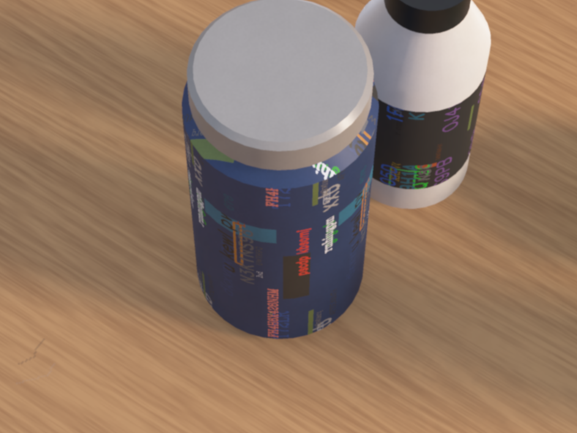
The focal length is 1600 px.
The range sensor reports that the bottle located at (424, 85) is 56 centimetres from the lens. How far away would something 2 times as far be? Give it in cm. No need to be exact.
112 centimetres.

